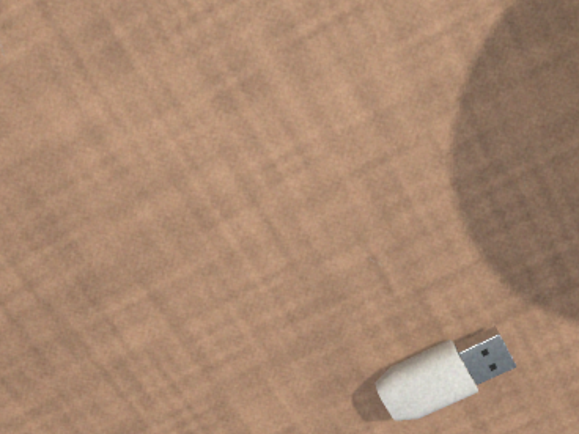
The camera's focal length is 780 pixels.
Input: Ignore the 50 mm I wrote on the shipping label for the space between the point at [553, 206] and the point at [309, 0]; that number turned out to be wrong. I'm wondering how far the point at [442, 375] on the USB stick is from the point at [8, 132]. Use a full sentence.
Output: The direct distance between the point at [442, 375] on the USB stick and the point at [8, 132] works out to 129 mm.
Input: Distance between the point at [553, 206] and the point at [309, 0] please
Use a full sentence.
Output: In the real scene, the point at [553, 206] and the point at [309, 0] are separated by 82 mm, point to point.
